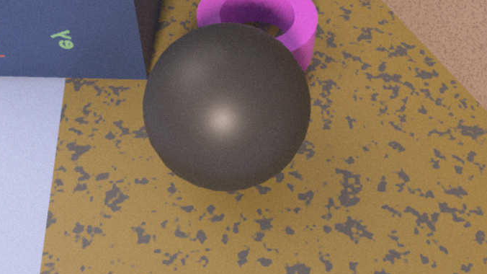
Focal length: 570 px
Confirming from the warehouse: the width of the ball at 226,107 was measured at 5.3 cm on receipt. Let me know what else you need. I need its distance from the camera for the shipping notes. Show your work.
Real span ~ 5.3 cm (given)
Endpoints: (157, 153), (296, 60)
Span in pixels = sqrt((296 - 157)**2 + (153 - 60)**2) = 167 px
Distance from the camera = focal length * real span / span in pixels = 570 * 5.3 / 167 = 18.1 cm
